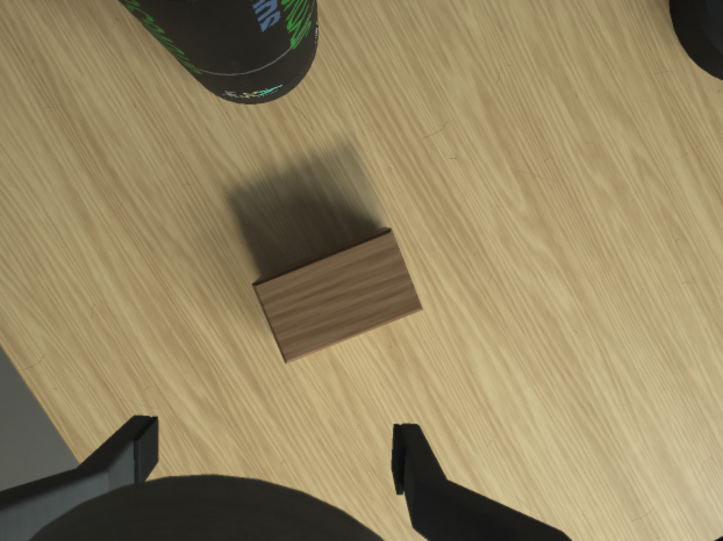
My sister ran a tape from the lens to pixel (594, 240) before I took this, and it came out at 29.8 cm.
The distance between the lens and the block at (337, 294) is 25.5 cm.
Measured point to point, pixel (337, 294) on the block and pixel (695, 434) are 23.2 cm apart.
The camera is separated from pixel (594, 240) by 29.8 cm.
